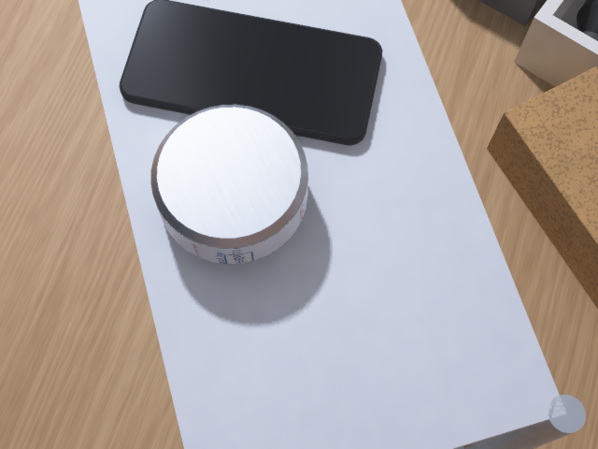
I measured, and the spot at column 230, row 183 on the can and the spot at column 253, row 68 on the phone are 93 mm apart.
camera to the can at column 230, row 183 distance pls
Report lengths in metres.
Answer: 0.451
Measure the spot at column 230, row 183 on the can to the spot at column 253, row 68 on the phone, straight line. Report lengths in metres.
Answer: 0.093
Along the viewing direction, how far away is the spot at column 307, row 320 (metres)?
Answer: 0.46
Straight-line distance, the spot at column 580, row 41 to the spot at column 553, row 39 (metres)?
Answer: 0.026
